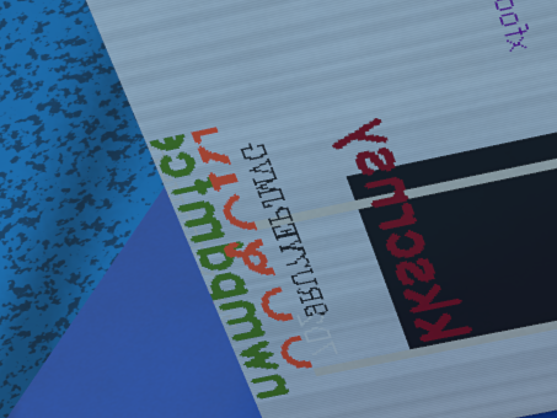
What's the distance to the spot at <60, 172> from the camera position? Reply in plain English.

Its depth is about 57.4cm.

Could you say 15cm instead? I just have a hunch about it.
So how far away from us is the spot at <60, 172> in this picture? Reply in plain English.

Close to 57.4cm.

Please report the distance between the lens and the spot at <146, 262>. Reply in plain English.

53.5cm, roughly.

